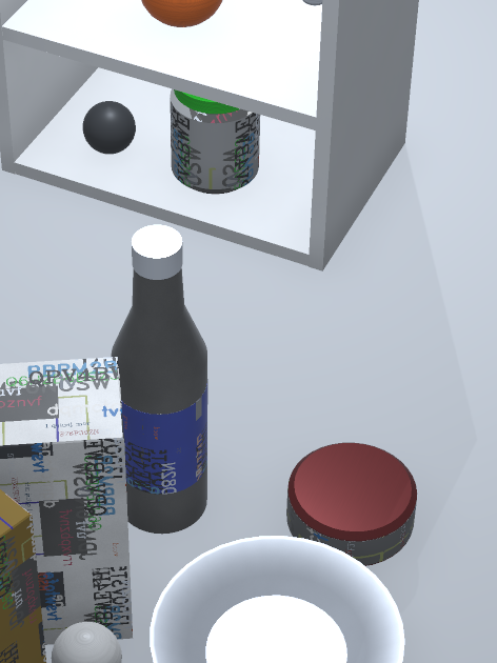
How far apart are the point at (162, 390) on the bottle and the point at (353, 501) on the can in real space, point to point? around 0.158 m
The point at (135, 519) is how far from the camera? around 1.207 m
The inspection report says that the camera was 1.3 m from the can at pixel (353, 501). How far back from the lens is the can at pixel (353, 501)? 1.3 m
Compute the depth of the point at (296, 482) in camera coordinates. around 1.312 m
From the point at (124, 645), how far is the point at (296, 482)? around 0.171 m
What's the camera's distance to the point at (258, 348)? around 1.465 m
